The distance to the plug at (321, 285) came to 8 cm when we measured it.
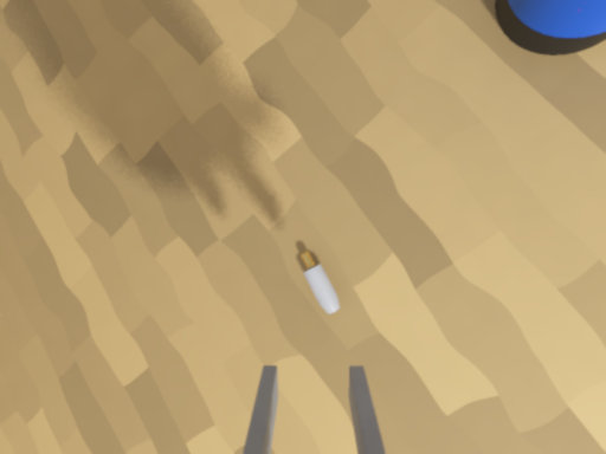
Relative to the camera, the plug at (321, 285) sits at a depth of 8 cm.
